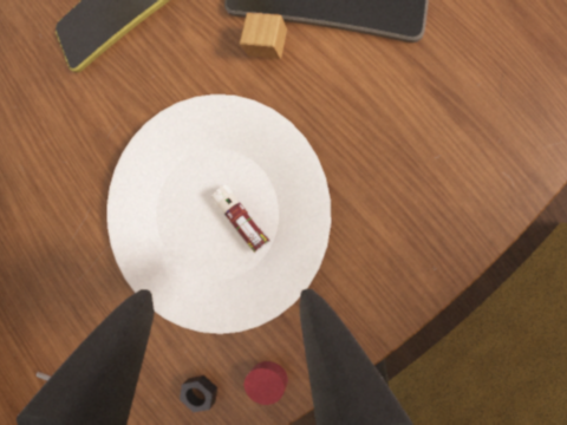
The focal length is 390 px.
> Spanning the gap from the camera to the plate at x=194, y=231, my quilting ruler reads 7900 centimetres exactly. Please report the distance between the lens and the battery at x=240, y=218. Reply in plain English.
Its depth is about 26.3 centimetres.
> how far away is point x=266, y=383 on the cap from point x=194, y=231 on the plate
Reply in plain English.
My estimate is 12.3 centimetres.
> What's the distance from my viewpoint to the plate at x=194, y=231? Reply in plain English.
That 7900 centimetres doesn't fit this picture. I'd estimate 28.4 centimetres.
